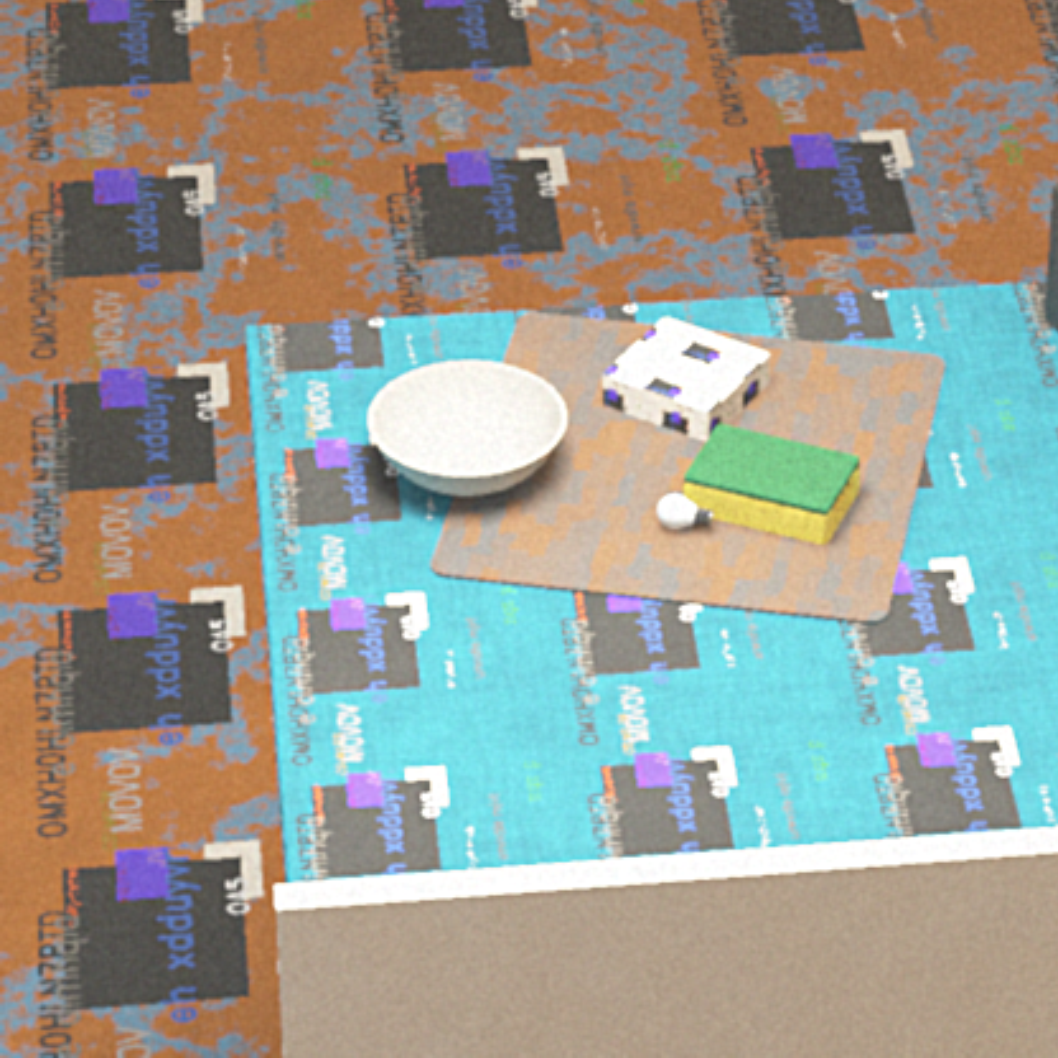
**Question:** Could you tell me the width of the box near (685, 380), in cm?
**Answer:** Around 10 centimeters across.

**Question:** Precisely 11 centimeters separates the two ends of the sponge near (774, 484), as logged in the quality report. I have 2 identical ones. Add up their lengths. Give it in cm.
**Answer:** That would be 22 centimeters.

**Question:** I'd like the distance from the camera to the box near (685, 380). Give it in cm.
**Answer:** 347 centimeters.

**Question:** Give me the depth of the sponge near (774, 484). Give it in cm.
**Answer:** That's 337 centimeters.

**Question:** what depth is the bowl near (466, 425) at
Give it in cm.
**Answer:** 345 centimeters from the camera.

